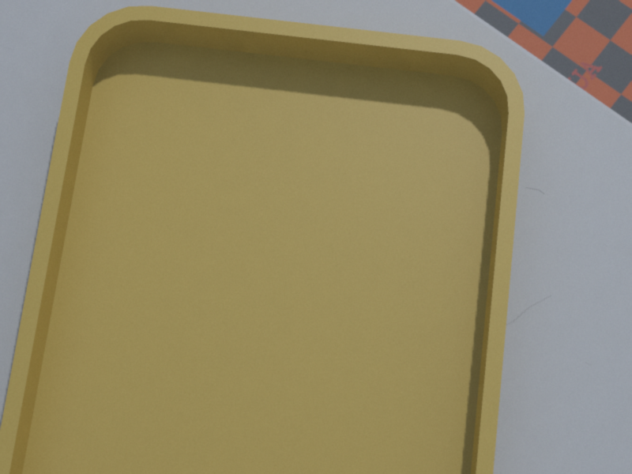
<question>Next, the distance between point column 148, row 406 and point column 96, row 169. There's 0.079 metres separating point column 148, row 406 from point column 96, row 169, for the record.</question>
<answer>0.079 metres.</answer>
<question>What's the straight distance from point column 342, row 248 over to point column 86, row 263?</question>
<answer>0.081 metres.</answer>
